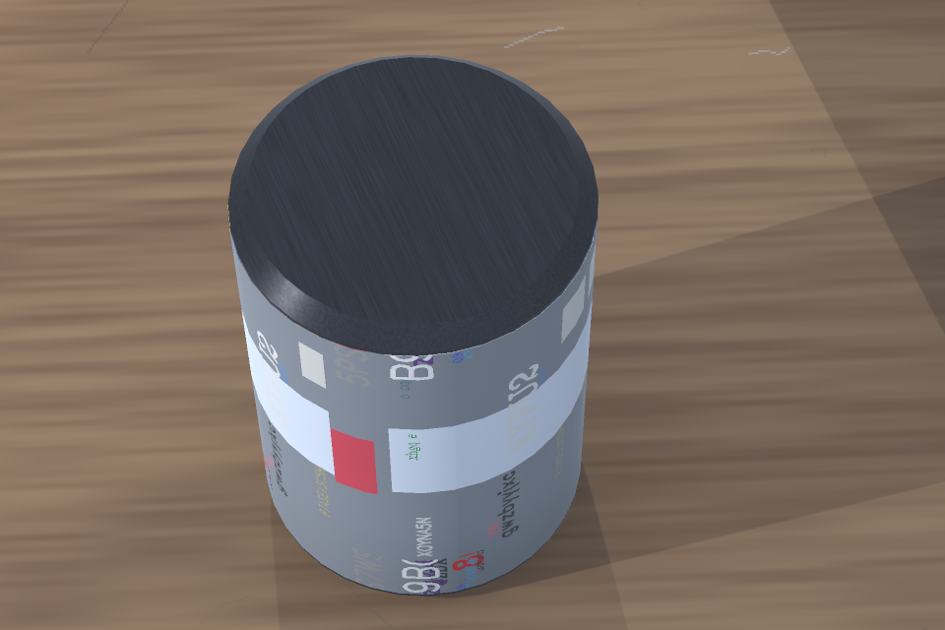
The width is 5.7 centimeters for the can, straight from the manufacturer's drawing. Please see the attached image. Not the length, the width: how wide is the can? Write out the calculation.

Physical size ≈ 5.7 cm (your figure)
So the width is 5.7 cm.
